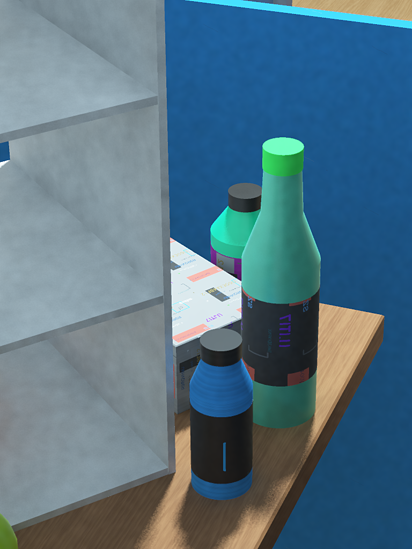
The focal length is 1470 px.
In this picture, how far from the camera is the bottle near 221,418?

The bottle near 221,418 sits about 1046 mm away.

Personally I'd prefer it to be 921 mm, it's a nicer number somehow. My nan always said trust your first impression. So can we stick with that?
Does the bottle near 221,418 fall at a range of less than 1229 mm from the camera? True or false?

True

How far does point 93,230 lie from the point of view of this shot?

I'd estimate 1108 mm.

